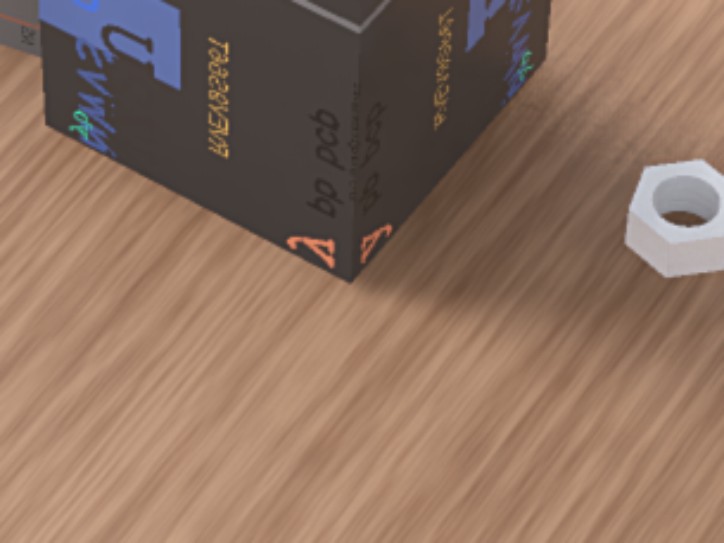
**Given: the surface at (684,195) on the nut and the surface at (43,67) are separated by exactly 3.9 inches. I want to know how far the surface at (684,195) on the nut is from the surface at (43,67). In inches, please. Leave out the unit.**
3.9

